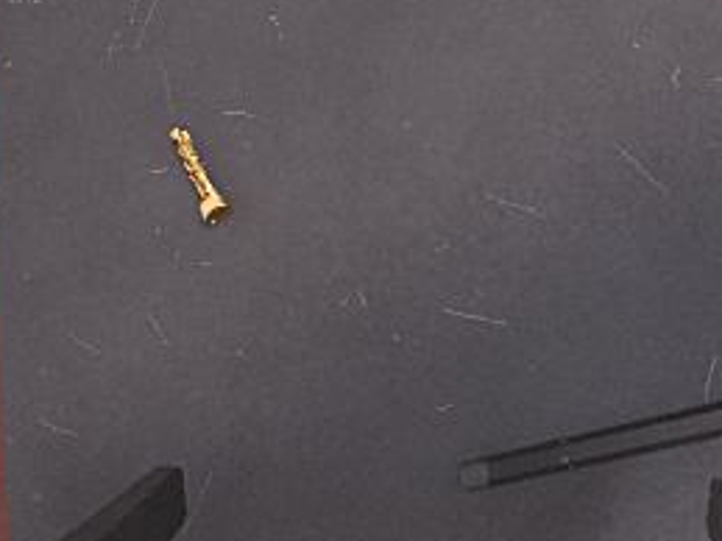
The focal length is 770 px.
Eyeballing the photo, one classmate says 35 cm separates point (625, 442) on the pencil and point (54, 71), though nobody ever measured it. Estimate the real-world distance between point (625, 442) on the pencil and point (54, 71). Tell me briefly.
About 26.2 cm.
